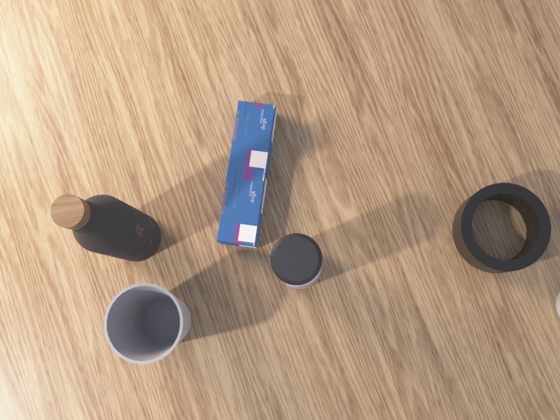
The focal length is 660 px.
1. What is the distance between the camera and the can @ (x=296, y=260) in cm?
66.6
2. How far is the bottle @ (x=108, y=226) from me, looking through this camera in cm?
64.5
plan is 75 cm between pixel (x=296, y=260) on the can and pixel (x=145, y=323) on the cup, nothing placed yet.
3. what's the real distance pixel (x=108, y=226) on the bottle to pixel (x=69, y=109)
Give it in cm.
26.4
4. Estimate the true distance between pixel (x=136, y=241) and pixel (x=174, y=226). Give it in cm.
10.2
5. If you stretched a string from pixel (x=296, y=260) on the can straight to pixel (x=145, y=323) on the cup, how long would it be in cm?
23.5
